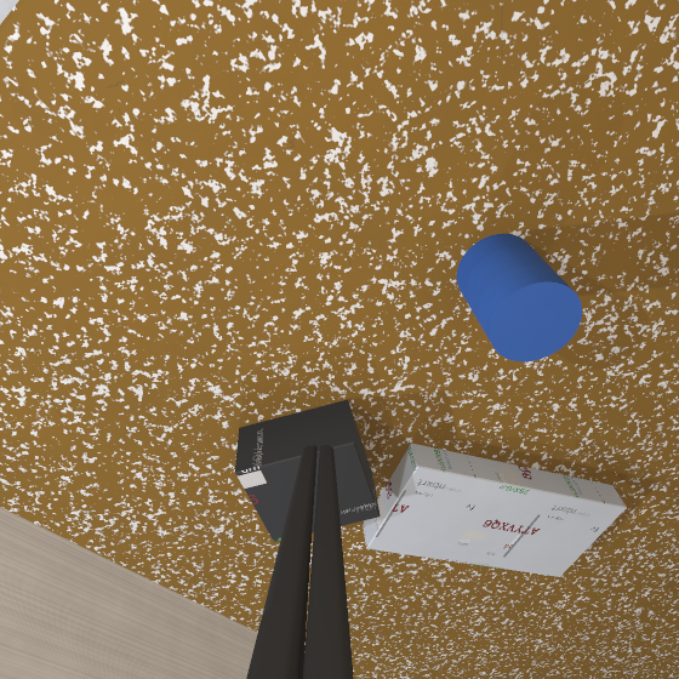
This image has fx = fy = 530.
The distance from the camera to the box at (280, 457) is 32.4 centimeters.
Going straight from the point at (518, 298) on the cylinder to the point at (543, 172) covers 7.7 centimeters.
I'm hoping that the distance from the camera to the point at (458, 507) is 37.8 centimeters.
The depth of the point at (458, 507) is 39.1 centimeters.
